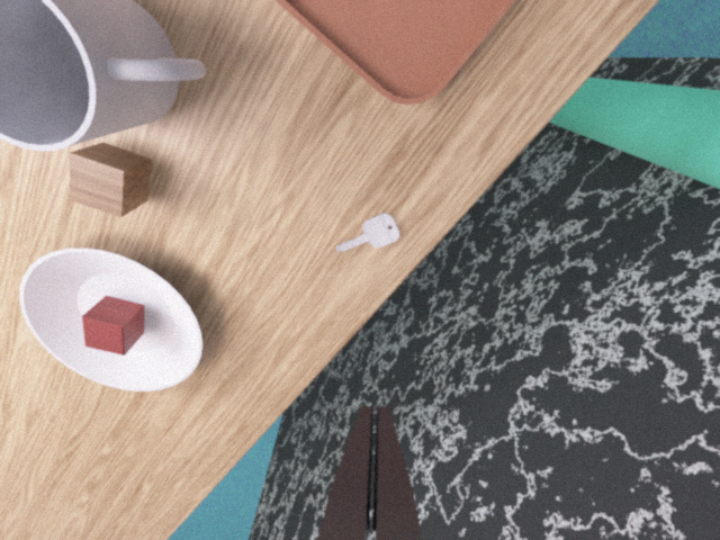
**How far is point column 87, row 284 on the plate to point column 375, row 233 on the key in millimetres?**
275

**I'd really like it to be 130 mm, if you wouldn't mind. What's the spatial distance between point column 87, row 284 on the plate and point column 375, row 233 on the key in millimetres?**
275

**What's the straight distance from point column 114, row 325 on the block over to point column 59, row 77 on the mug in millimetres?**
195

